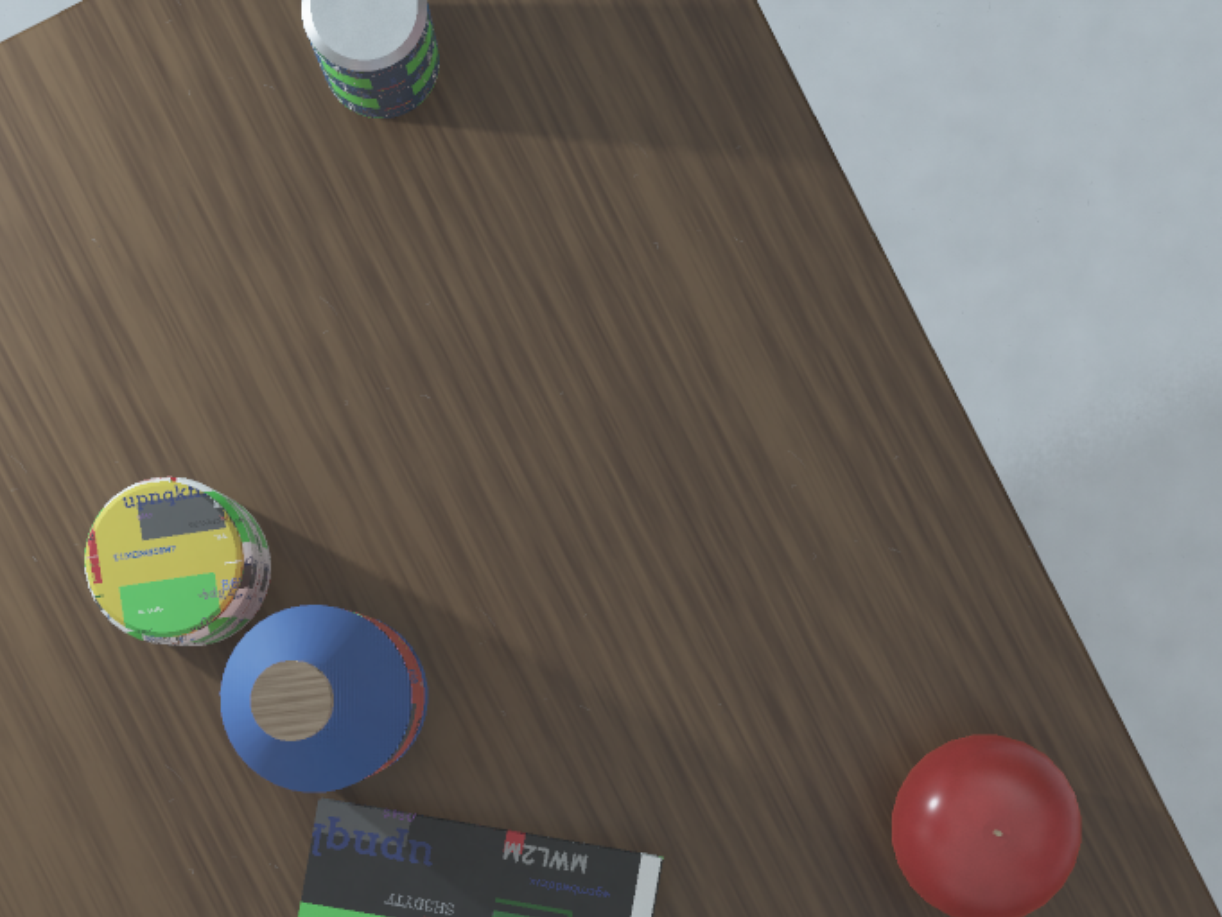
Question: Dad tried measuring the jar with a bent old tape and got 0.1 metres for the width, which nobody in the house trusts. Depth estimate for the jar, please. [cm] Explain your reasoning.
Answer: True size ~ 8.3 cm
Edges: (85, 561), (270, 561)
Size in pixels = 270 - 85 = 185 px
Focal length ~ 3510 px
Distance = focal length * true size / size in pixels = 3510 * 8.3 / 185 = 157.5 cm
